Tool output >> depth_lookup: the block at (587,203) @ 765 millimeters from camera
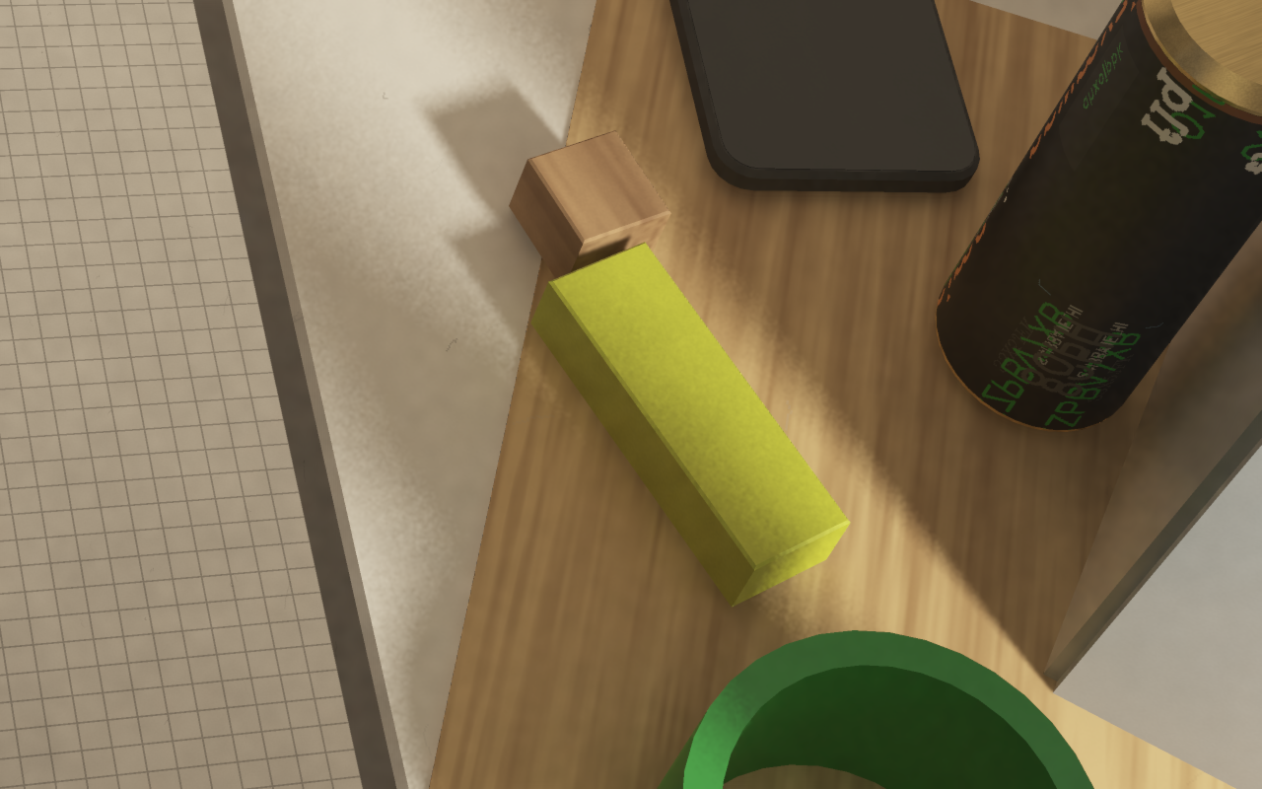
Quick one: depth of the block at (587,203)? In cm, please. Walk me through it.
Depth = 76.5 cm, as given
There's nothing to calculate: the depth is 76.5 cm.
